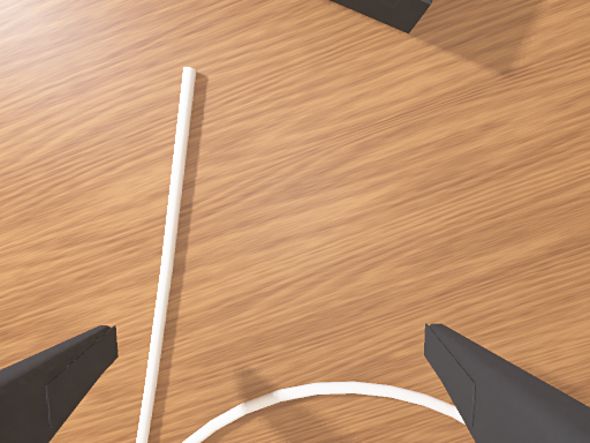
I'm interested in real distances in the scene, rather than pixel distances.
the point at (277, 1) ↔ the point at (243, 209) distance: 3.2 in
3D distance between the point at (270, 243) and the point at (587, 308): 5.3 in
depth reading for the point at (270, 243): 6.2 in
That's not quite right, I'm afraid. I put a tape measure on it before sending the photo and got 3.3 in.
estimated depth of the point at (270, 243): 3.3 in
